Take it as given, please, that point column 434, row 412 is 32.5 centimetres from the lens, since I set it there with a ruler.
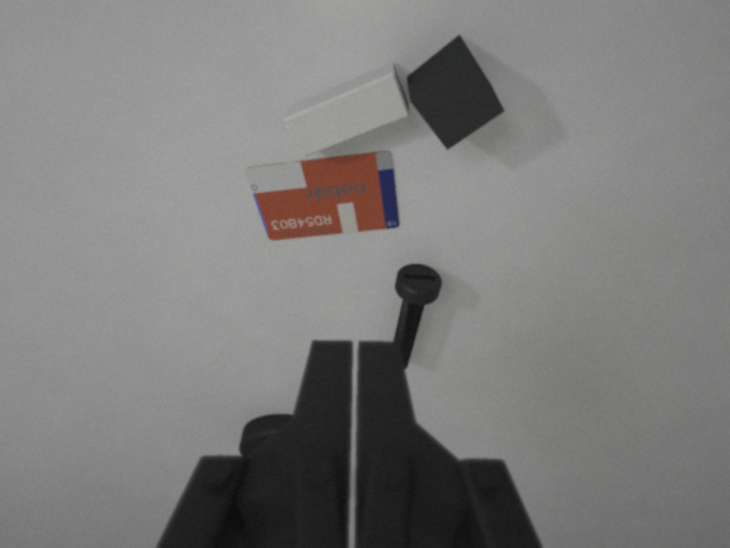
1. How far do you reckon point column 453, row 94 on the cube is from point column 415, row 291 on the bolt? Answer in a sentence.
It comes to 9.3 centimetres.
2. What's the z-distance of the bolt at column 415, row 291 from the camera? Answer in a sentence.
It's 21.5 centimetres away.
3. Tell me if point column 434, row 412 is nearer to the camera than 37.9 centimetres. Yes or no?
yes
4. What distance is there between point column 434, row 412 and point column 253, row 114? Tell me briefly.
Straight line: 23.4 centimetres.
